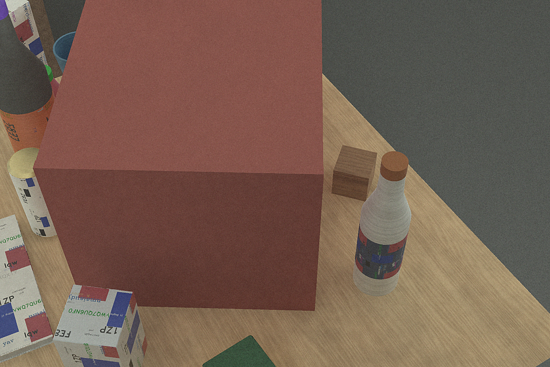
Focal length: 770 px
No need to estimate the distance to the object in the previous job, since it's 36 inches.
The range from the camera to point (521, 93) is 97 inches.
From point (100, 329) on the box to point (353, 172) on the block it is 17 inches.
